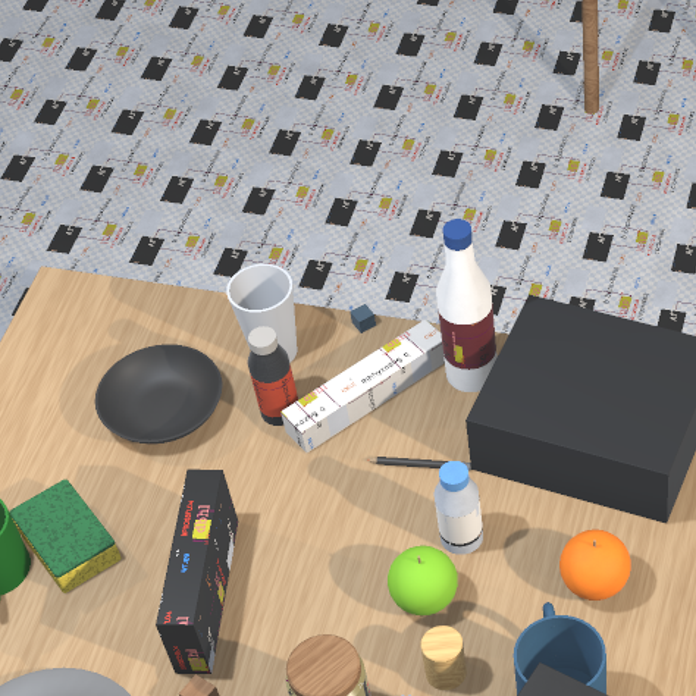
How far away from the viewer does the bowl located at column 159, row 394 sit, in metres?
About 1.98m.
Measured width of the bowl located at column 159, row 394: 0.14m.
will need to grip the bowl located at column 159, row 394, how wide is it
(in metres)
0.14m wide.
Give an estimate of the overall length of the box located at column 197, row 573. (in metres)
0.21m.
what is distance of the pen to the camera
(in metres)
The depth is 1.9m.
